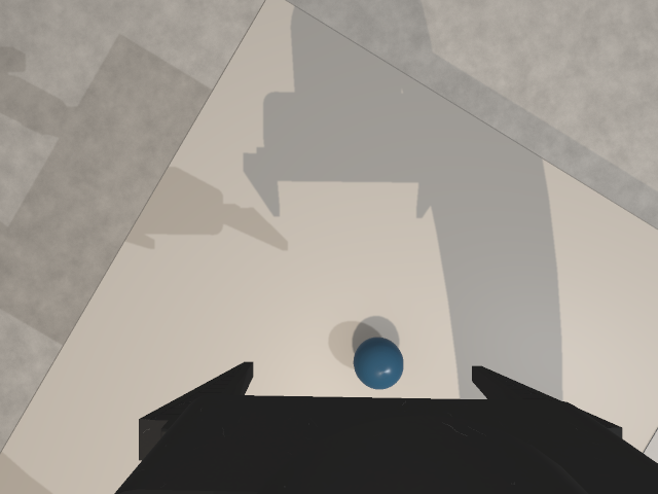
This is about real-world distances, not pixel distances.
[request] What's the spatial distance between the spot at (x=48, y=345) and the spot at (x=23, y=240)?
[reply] Around 30.5 centimetres
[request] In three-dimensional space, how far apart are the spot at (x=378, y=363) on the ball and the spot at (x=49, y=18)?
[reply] Around 128.6 centimetres
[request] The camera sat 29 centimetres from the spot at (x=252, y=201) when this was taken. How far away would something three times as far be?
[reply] 87 centimetres
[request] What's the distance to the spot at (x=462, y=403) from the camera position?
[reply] Around 9.2 centimetres
